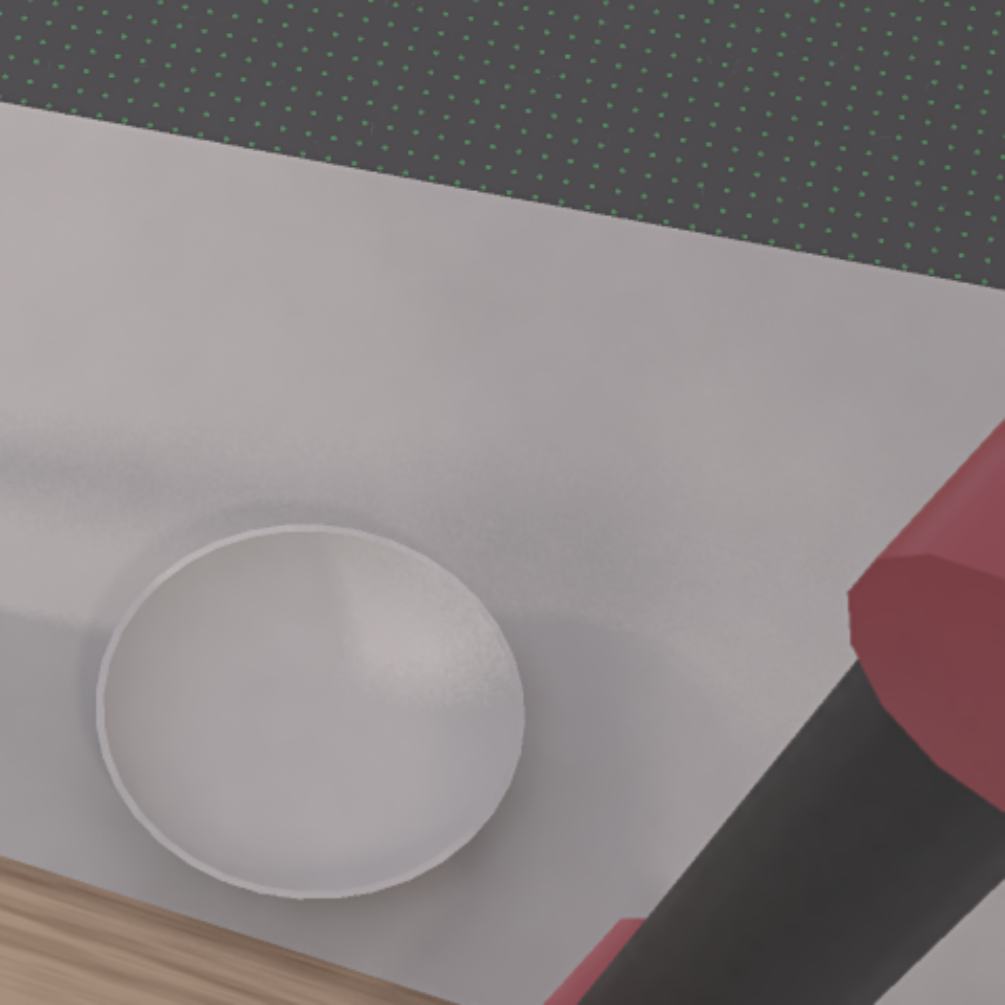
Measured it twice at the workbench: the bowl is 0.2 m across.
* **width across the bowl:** 0.2 m
